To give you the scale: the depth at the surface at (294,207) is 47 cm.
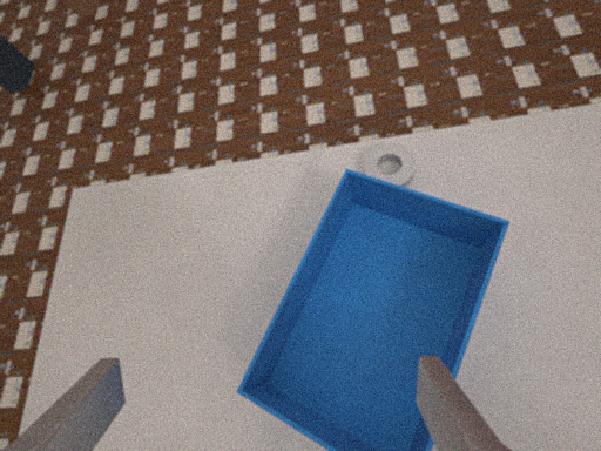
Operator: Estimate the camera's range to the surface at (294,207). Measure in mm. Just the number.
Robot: 470
